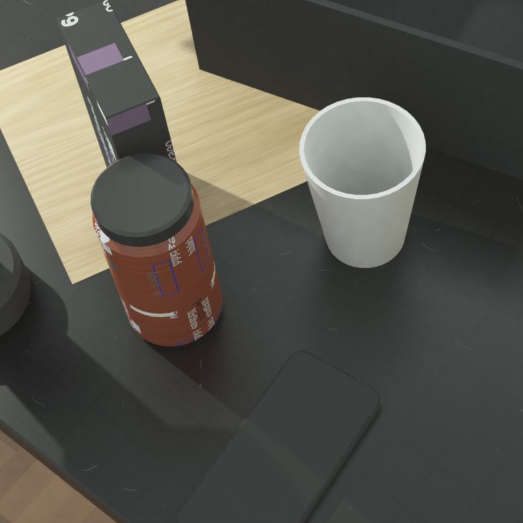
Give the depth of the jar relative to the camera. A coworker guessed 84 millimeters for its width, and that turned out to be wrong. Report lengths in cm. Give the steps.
Actual span ≈ 6.4 cm
Edges: (107, 261), (207, 237)
Span in pixels = √((207 - 107)² + (261 - 237)²) = 103 px
Focal length ≈ 1220 px
Depth = focal length × actual span / span in pixels = 1220 × 6.4 / 103 = 75.8 cm
